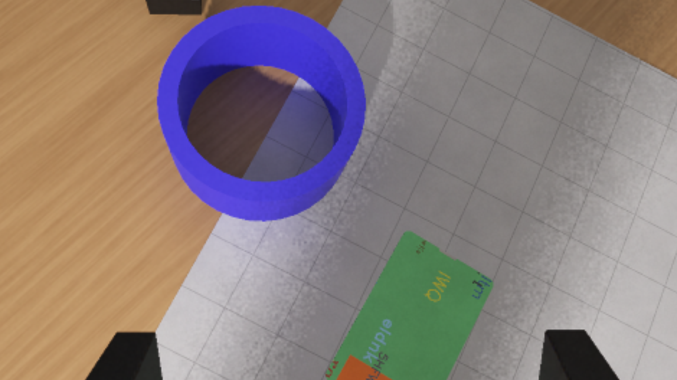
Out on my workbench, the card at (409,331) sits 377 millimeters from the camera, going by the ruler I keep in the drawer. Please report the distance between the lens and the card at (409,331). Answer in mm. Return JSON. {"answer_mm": 377}
